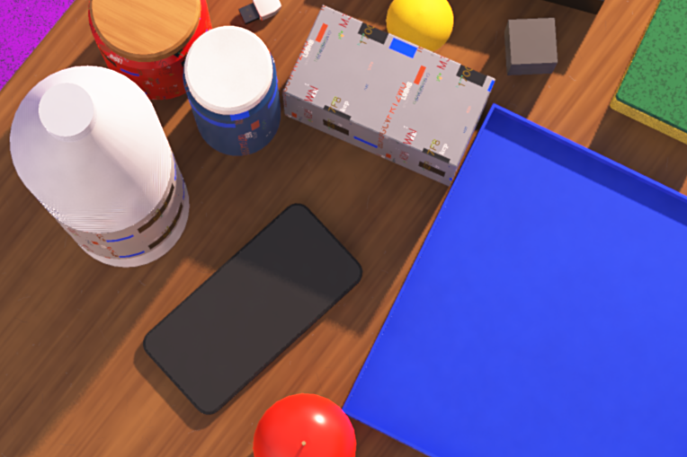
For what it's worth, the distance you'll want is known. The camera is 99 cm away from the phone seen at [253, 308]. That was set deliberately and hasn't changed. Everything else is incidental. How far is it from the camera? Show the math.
Depth ~ 99.0 cm, as given
So the depth is 99.0 cm.
